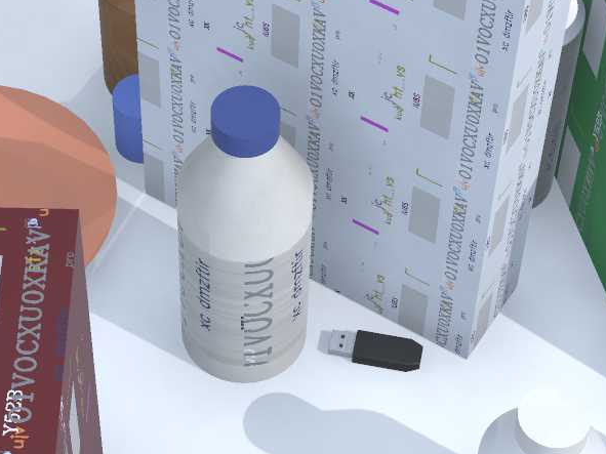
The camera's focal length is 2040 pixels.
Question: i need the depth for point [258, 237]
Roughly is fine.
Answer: 0.9 m

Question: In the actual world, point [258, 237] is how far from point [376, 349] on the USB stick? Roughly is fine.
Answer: 0.13 m

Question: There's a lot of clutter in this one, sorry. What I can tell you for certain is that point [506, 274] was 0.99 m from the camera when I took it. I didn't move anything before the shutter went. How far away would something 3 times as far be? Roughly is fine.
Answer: 2.97 m

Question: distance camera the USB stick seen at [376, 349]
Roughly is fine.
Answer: 0.99 m

